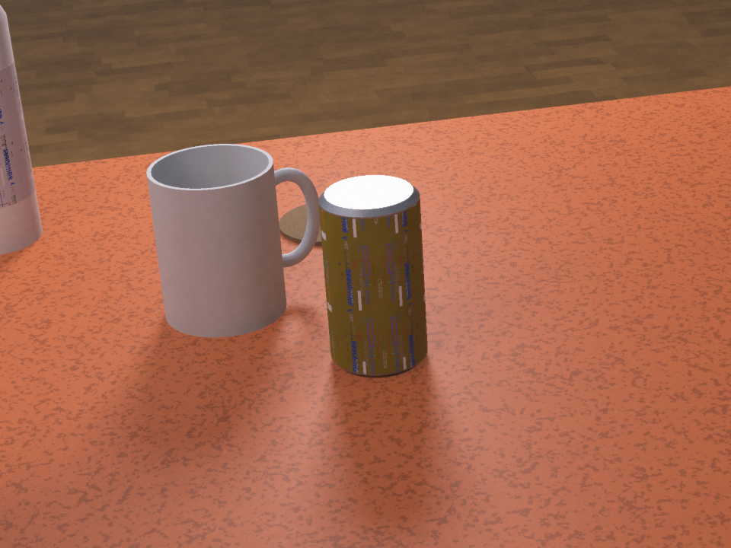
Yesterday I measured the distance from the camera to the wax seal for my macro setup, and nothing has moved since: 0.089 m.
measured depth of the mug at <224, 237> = 1.051 m.
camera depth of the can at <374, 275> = 0.978 m.
